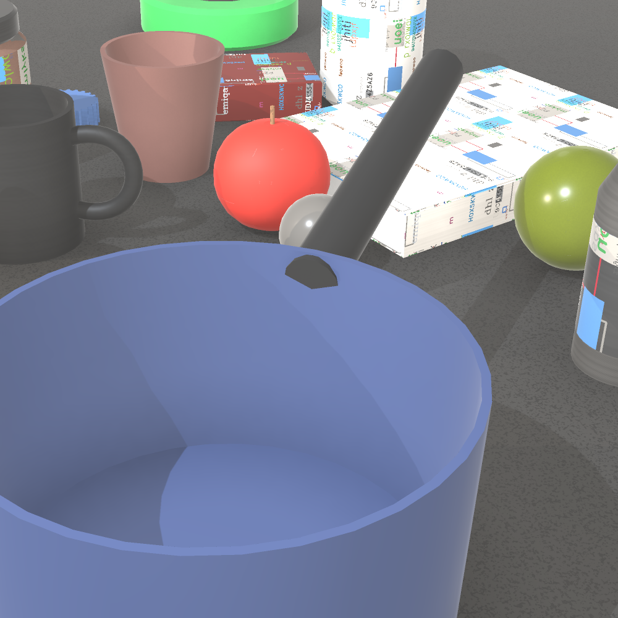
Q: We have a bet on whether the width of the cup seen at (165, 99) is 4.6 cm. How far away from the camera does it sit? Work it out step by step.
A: Physical span ≈ 6.3 cm
Edges: (112, 106), (216, 106)
Span in pixels = 216 - 112 = 104 px
Focal length ≈ 1110 px
Distance = focal length * physical span / span in pixels = 1110 * 6.3 / 104 = 67.2 cm
